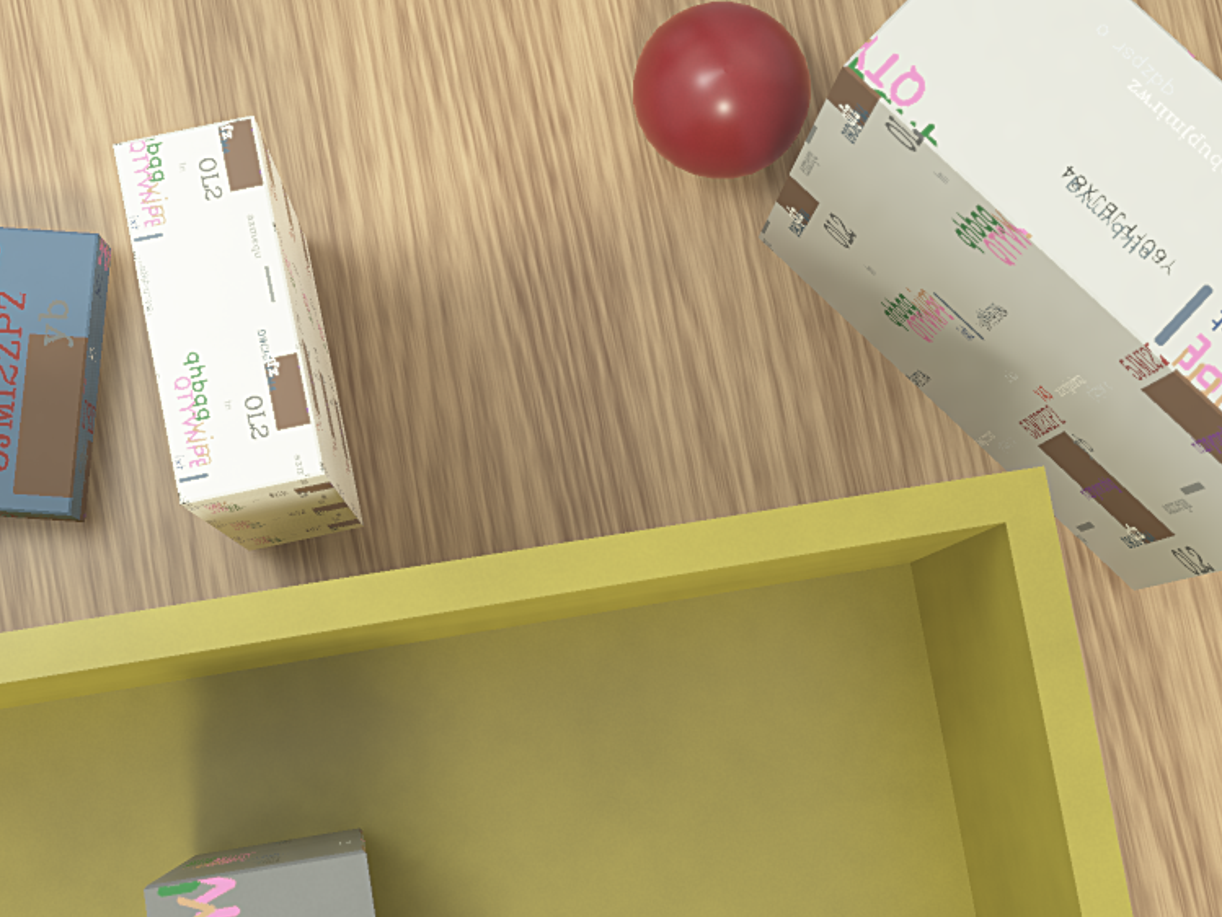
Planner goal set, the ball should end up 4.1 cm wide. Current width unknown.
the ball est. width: 5.3 cm
